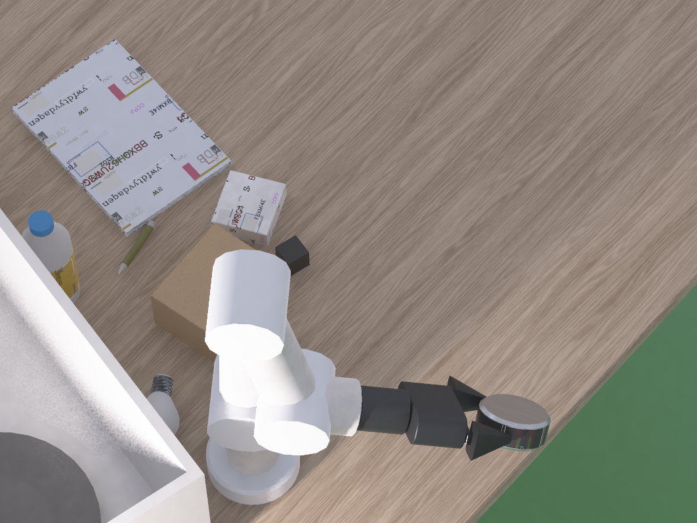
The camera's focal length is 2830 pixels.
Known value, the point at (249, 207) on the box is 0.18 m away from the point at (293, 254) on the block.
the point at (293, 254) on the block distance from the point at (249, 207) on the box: 0.18 m
